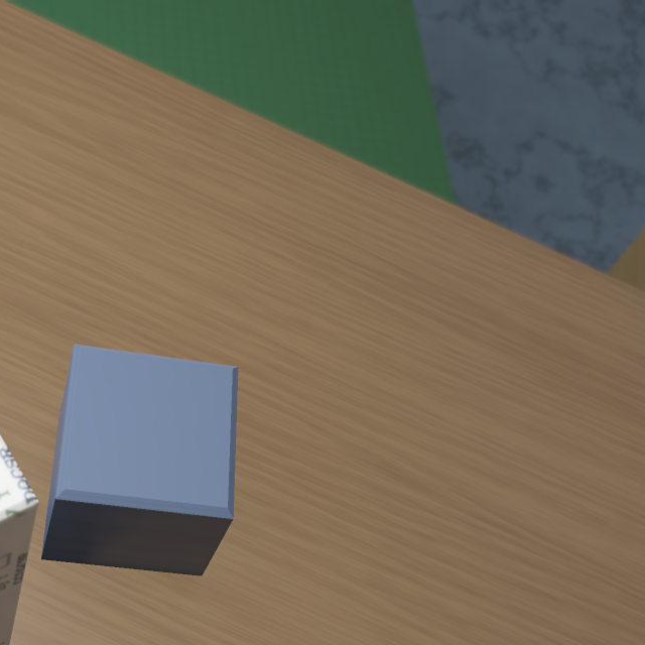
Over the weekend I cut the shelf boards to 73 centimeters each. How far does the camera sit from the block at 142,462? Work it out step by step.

True span: about 3.1 cm
Edges: (54, 451), (234, 473)
Span in the image = sqrt((234 - 54)^2 + (473 - 451)^2) = 181 px
Focal length: about 1190 px
Depth = focal length * true span / span in the image = 1190 * 3.1 / 181 = 20.4 cm
